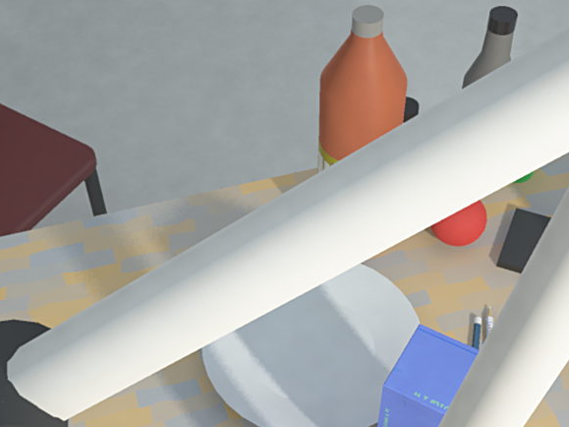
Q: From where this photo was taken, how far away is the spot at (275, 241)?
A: 36.8 cm
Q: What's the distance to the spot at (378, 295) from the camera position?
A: 99.8 cm
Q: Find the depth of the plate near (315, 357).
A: 95.6 cm
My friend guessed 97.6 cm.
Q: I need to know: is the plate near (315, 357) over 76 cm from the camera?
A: yes
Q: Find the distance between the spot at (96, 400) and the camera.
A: 41.4 cm
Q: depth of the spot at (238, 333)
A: 97.3 cm
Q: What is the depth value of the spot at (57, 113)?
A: 244 cm
